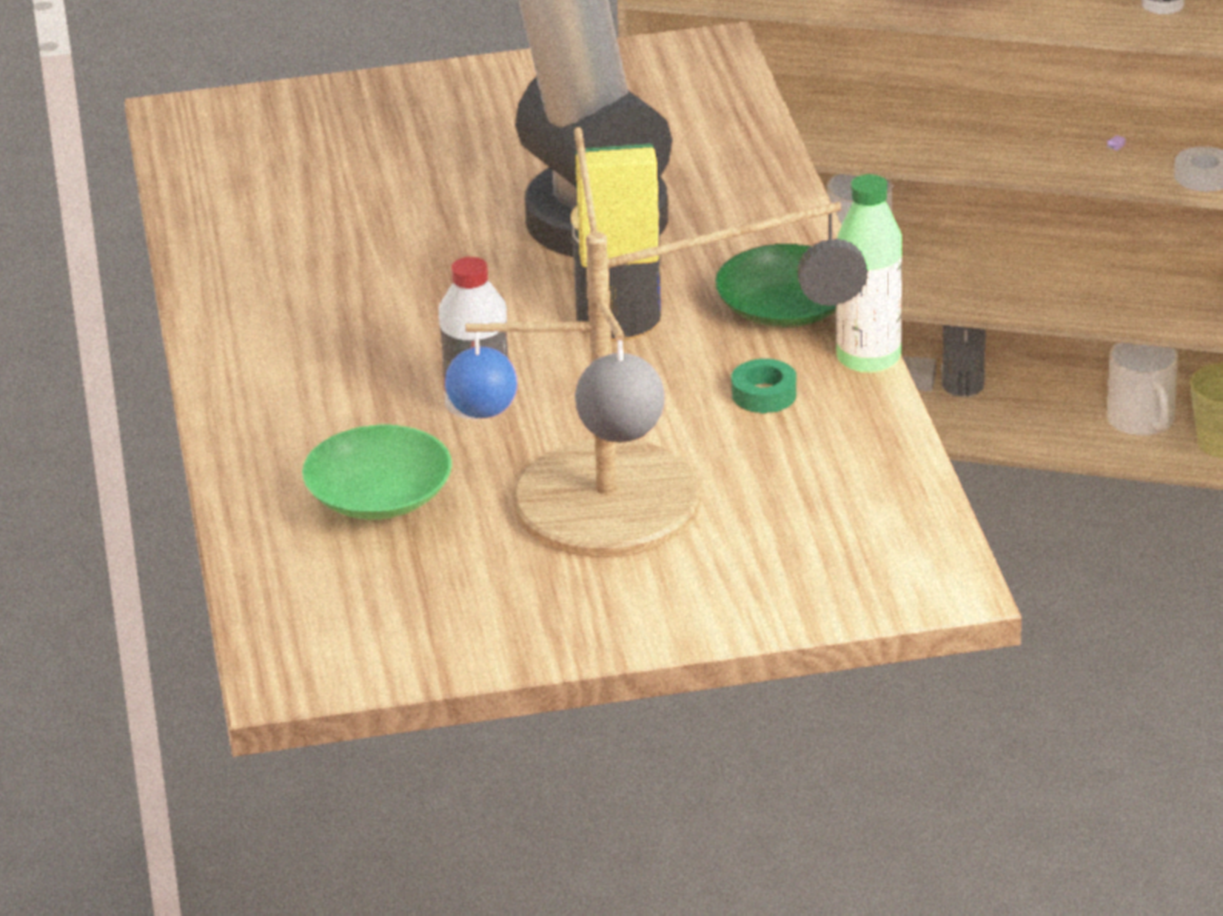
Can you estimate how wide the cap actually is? about 0.05 m
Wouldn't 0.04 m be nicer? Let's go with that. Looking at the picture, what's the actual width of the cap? about 0.05 m
